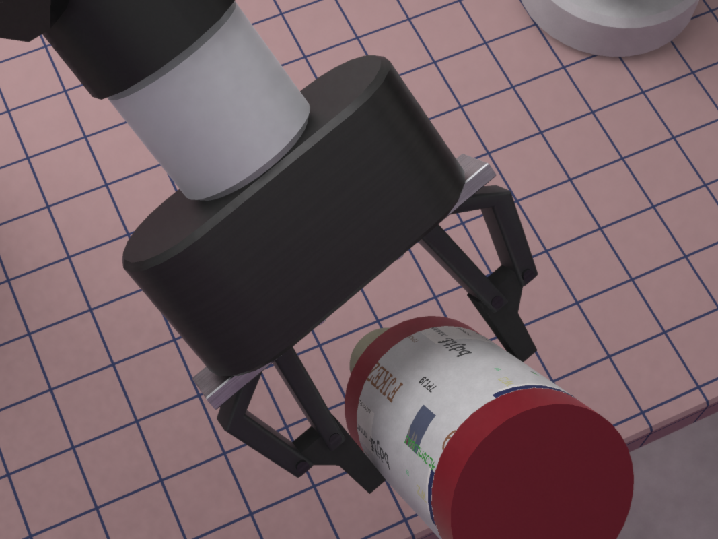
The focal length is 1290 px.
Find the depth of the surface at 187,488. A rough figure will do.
0.62 m

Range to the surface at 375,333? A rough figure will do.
0.53 m

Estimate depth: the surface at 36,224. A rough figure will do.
0.69 m

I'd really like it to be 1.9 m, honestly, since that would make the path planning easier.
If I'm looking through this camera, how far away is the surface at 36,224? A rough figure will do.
0.69 m

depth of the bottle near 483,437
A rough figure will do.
0.4 m

